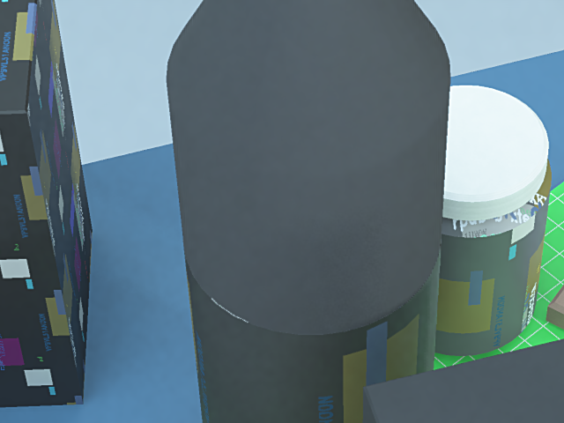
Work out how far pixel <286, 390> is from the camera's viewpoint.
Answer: About 626 millimeters.
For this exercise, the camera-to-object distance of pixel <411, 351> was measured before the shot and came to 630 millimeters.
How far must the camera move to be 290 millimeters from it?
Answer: 340 millimeters.
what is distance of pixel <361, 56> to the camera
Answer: About 529 millimeters.
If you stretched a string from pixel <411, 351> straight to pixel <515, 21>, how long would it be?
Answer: About 1414 millimeters.
